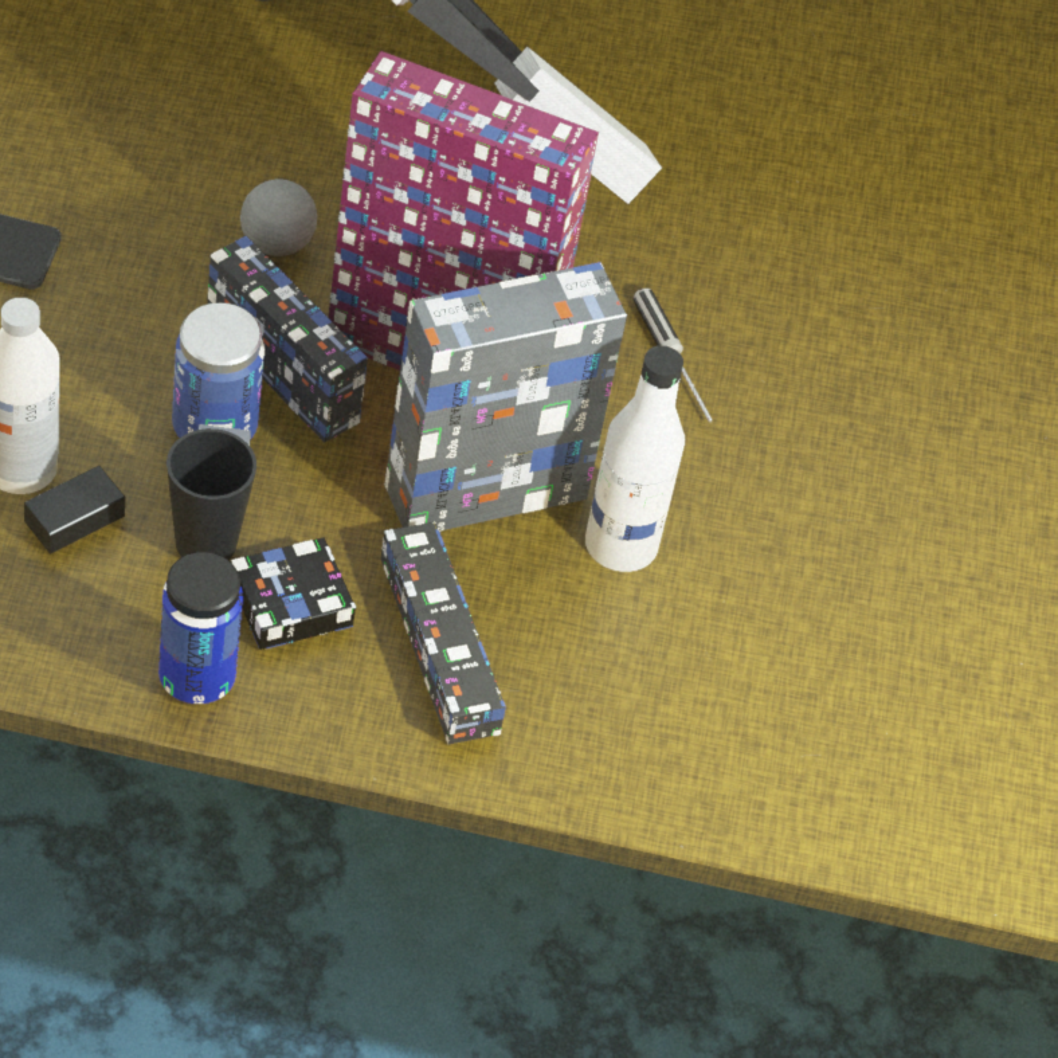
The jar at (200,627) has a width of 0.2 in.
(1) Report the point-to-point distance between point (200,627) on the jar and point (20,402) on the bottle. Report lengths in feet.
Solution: The distance is about 0.8 ft.
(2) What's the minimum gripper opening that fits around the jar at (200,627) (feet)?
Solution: About 0.2 ft, going by the photo. Is 0.2 in a typo?
